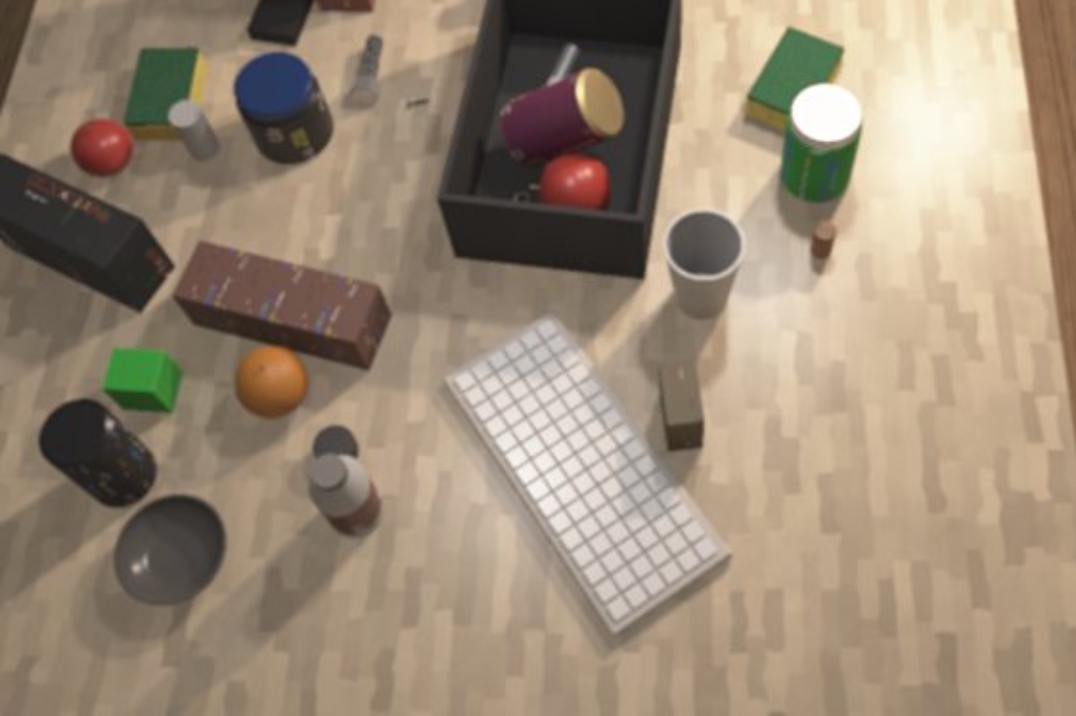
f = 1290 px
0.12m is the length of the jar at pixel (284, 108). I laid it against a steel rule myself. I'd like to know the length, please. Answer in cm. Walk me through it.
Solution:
Physical size = 12.0 cm, as given
There's nothing to calculate: the length is 12.0 cm.
